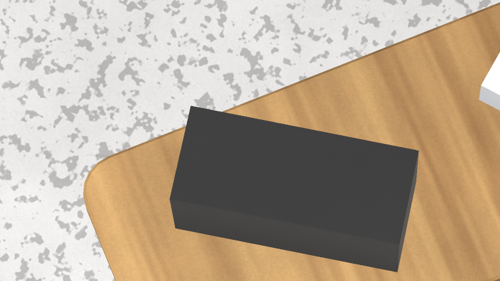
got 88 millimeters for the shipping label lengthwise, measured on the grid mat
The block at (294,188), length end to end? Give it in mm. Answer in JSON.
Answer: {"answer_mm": 72}
